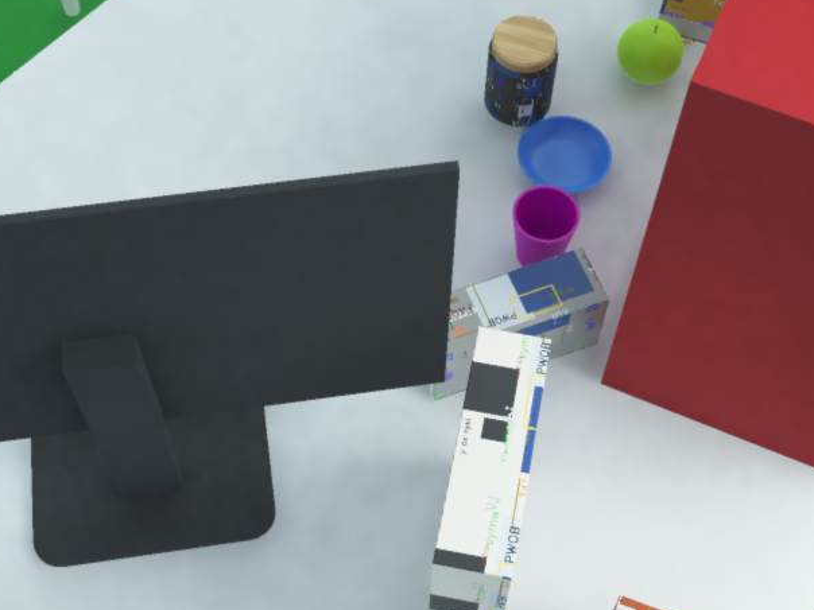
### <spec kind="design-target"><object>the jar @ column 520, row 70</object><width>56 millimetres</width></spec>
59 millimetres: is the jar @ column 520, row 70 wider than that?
Yes.

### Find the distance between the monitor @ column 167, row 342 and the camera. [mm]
About 1112 millimetres.

